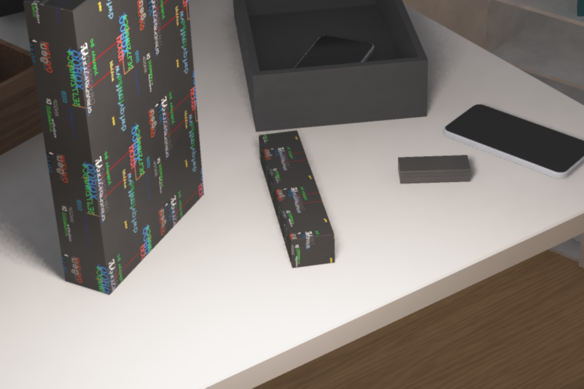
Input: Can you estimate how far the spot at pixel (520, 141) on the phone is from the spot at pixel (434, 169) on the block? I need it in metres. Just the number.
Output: 0.12
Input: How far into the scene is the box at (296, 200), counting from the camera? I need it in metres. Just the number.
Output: 1.39
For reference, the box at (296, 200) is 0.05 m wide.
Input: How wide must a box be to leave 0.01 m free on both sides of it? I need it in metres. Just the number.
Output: 0.07
